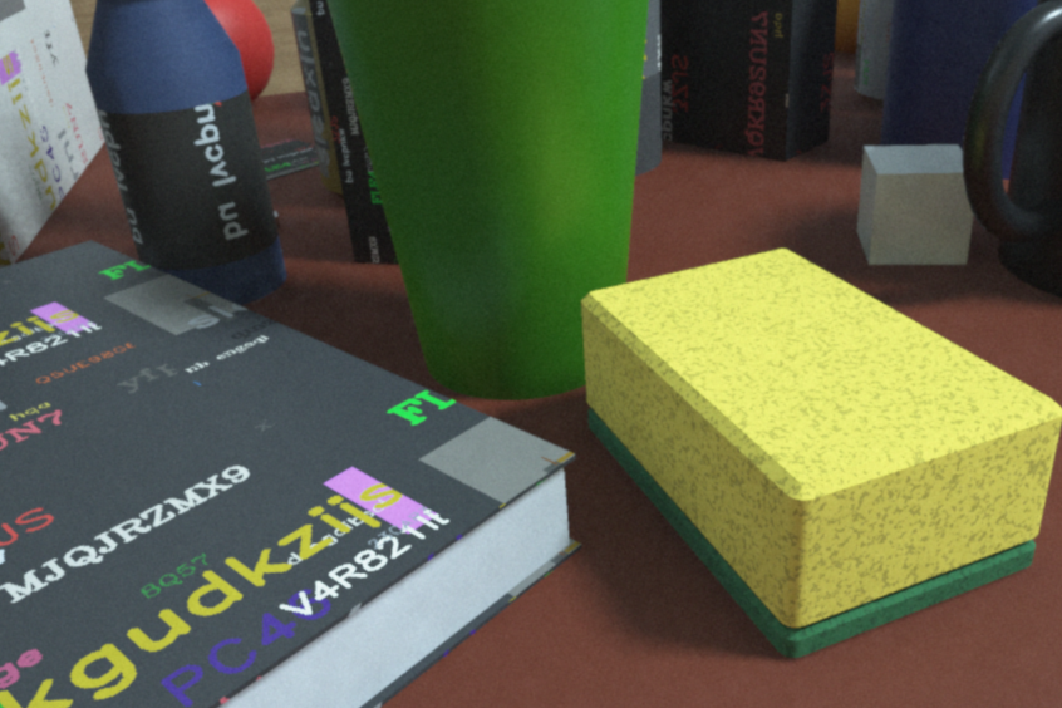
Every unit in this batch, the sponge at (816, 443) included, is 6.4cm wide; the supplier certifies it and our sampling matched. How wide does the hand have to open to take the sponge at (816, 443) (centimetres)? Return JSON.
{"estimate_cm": 6.4}

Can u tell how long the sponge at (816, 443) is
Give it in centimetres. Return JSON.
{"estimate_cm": 9}

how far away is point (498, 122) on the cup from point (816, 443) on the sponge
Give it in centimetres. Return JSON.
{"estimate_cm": 9.8}

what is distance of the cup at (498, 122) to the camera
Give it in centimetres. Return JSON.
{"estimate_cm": 20.7}

